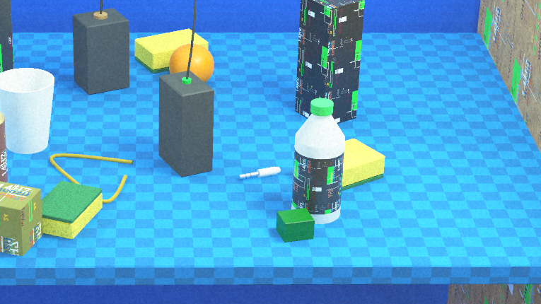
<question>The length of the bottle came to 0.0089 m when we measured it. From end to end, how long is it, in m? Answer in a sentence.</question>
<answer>I think there's been a mix-up: it looks like 0.17 m, not 0.0089 m.</answer>
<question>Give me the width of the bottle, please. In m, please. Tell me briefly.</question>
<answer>Around 0.07 m across.</answer>
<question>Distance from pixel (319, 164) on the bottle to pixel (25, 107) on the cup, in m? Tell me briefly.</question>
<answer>Approximately 0.46 m.</answer>
